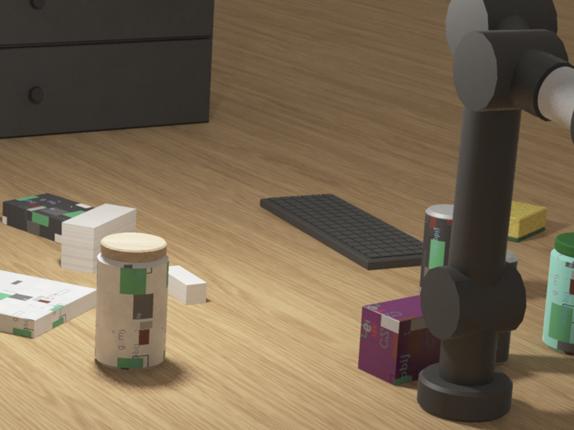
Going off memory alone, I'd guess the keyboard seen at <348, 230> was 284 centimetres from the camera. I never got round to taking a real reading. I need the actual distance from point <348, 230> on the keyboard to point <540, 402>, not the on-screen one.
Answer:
Looks like 66 centimetres.
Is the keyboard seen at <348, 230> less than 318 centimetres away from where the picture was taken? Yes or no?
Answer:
Yes
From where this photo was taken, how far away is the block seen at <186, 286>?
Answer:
Maybe 216 centimetres.
